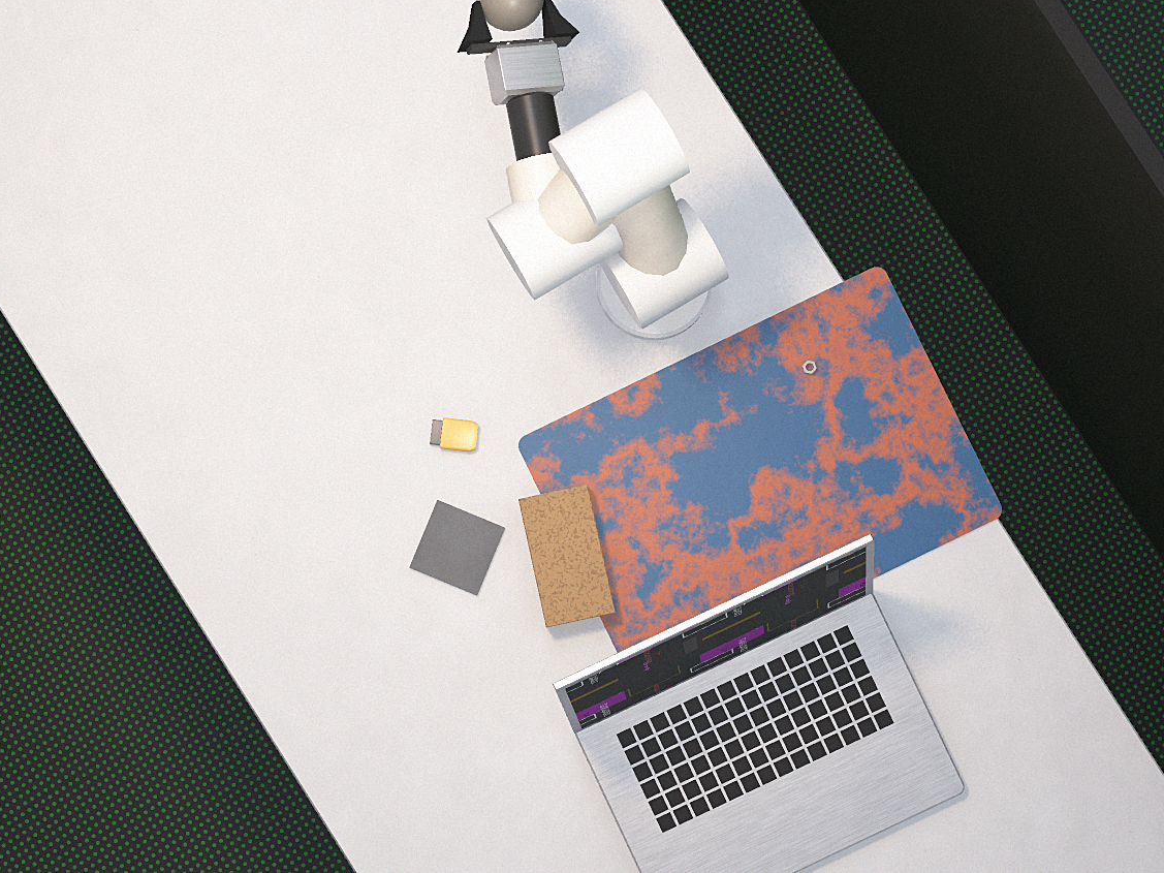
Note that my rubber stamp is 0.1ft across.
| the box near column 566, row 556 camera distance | 10ft |
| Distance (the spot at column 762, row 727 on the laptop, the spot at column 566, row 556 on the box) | 1ft |
